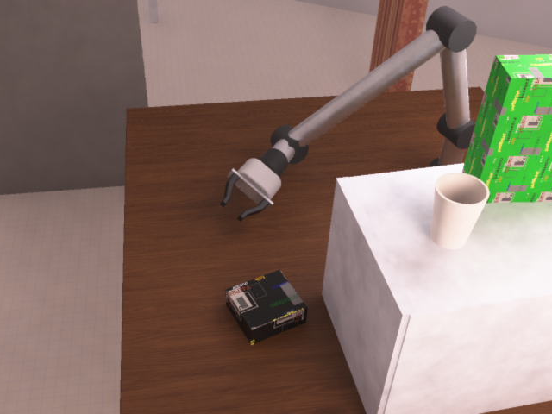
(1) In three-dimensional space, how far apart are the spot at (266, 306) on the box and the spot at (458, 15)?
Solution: Between the spot at (266, 306) on the box and the spot at (458, 15), the distance is 598 mm.
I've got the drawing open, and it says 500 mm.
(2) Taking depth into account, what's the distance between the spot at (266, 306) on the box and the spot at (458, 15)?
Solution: Going straight from the spot at (266, 306) on the box to the spot at (458, 15) covers 500 mm.
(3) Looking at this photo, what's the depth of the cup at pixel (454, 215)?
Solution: Along the camera's viewing axis, the cup at pixel (454, 215) is 696 mm out.
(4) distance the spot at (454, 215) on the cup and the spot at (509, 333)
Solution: Measured in 3D, the distance from the spot at (454, 215) on the cup to the spot at (509, 333) is 148 mm.
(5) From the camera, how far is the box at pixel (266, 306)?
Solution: The range from the camera to the box at pixel (266, 306) is 902 mm.
